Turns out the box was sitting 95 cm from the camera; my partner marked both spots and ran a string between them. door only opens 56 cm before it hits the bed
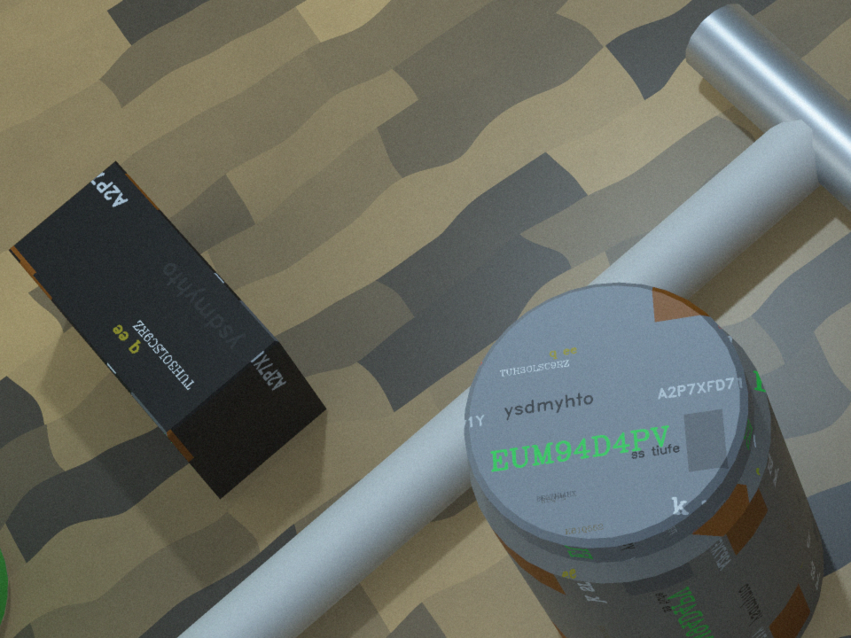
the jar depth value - 80 cm
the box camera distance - 95 cm
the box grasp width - 5 cm
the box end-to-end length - 11 cm
